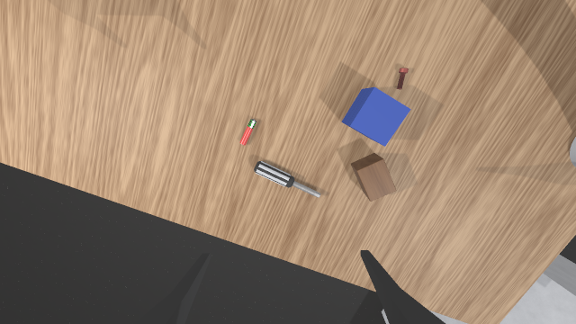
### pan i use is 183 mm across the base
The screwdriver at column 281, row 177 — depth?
The camera is 365 mm from the screwdriver at column 281, row 177.

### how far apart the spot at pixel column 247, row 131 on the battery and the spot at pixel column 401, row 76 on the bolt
It comes to 247 mm.

